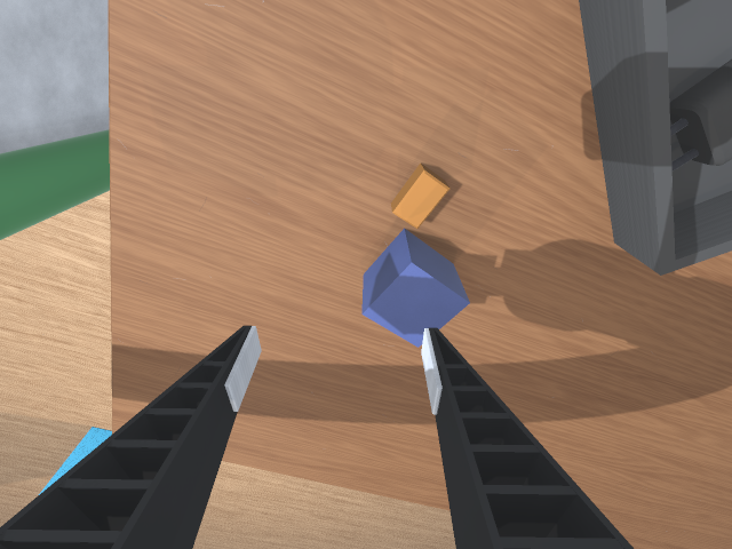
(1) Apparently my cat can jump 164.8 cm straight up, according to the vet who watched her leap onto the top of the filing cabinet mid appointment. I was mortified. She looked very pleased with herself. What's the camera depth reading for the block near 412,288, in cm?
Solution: 17.8
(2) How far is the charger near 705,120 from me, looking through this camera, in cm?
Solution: 14.8
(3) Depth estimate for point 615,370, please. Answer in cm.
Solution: 27.3
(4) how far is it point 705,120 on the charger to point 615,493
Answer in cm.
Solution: 43.1
